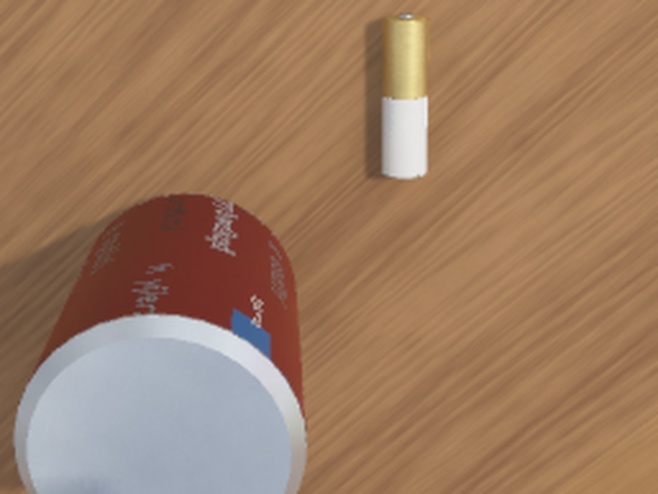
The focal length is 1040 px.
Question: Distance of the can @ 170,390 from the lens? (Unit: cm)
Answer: The distance from the camera to the can @ 170,390 is 25.2 centimeters.

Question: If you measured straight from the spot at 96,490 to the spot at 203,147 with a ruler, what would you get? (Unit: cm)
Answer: The straight-line distance between the spot at 96,490 and the spot at 203,147 is 12.8 centimeters.

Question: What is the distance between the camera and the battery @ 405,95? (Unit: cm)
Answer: The depth of the battery @ 405,95 is 32.8 centimeters.

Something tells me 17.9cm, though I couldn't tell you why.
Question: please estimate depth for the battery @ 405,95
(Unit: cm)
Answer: The camera sees the battery @ 405,95 at a depth of 32.8 centimeters.

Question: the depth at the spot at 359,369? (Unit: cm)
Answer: Seen from the camera, the spot at 359,369 lies at a depth of 37.5 centimeters.

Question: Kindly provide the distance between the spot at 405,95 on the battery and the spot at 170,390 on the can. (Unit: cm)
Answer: The spot at 405,95 on the battery and the spot at 170,390 on the can are 12.8 centimeters apart.

